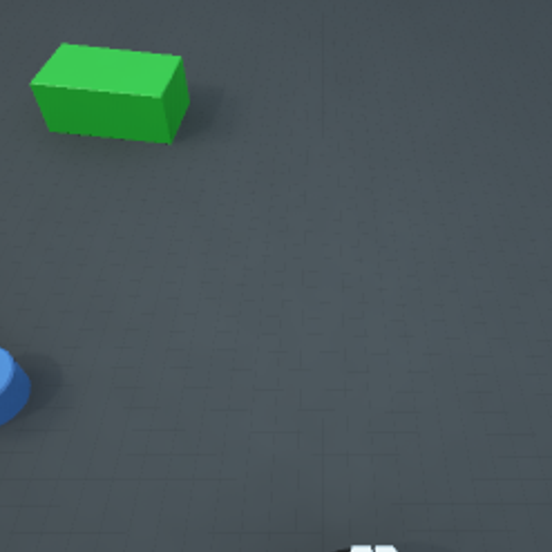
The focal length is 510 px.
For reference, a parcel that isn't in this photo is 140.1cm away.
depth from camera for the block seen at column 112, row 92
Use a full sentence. In camera coordinates, the block seen at column 112, row 92 has a depth of 42cm.
